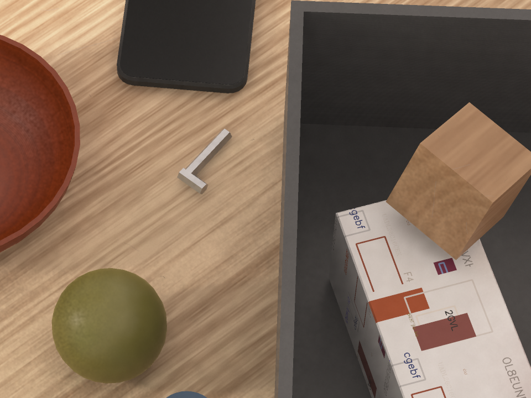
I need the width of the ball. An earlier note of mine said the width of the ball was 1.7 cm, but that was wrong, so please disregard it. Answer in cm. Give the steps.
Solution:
Depth: about 120.5 cm
Edge pixels: (52, 325), (166, 325)
Apparent size = 166 - 52 = 114 px
Focal length: about 2240 px
Actual size = depth * apparent size / focal length = 120.5 * 114 / 2240 = 6.1 cm
